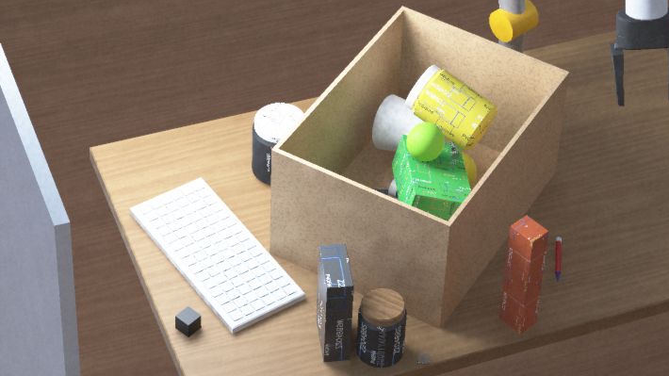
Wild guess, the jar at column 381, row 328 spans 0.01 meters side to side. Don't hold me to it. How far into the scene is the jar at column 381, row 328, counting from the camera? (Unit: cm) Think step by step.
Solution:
Physical span ≈ 6.8 cm
Edges: (357, 326), (404, 329)
Span in pixels = √((404 - 357)² + (329 - 326)²) = 47 px
Focal length ≈ 2100 px
Distance = focal length × physical span / span in pixels = 2100 × 6.8 / 47 = 303.8 cm
